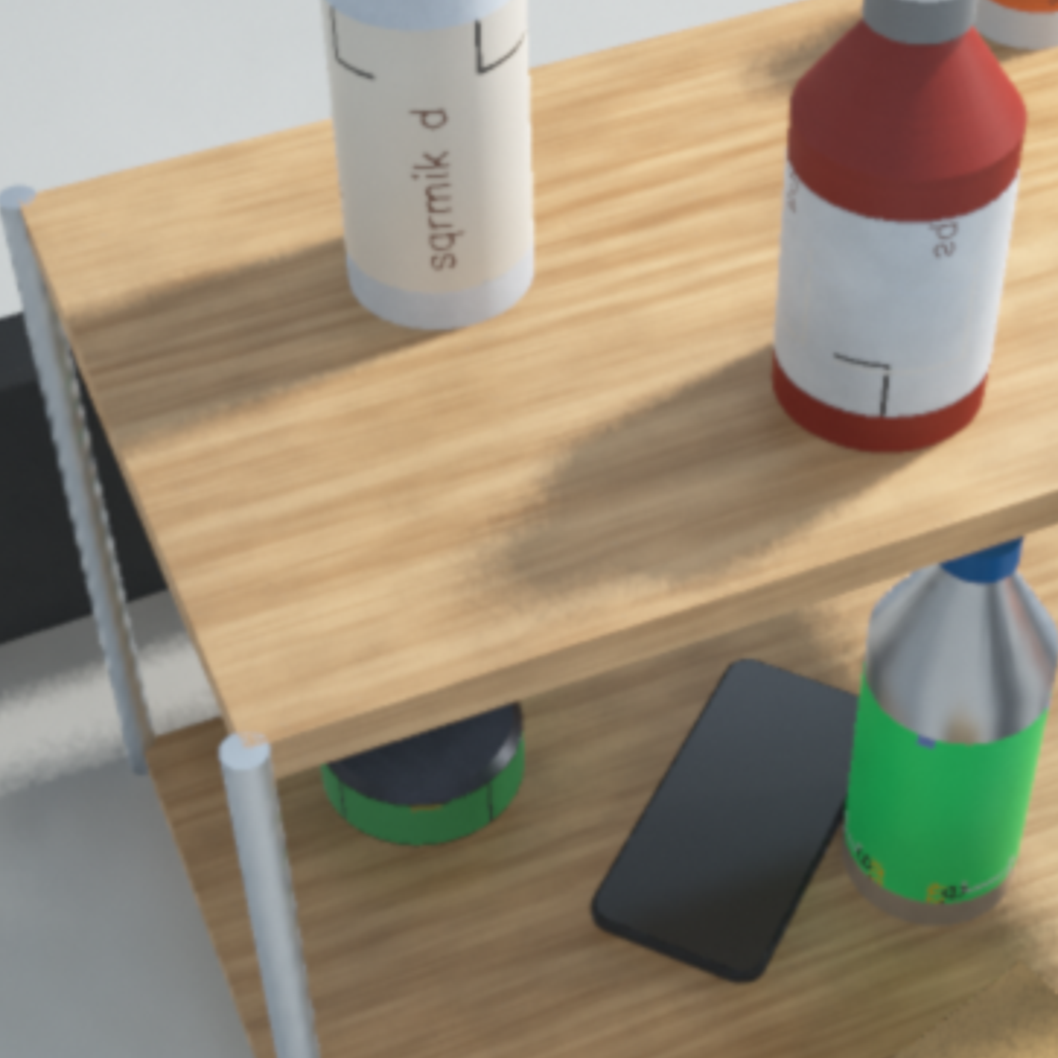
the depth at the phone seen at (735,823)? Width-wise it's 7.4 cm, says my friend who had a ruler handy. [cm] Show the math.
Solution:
True span: about 7.4 cm (as stated)
Opposite edges: (662, 778), (821, 859)
Span in pixels = sqrt((821 - 662)^2 + (859 - 778)^2) = 178 px
Focal length: about 2310 px
Depth = focal length * true span / span in pixels = 2310 * 7.4 / 178 = 96.0 cm
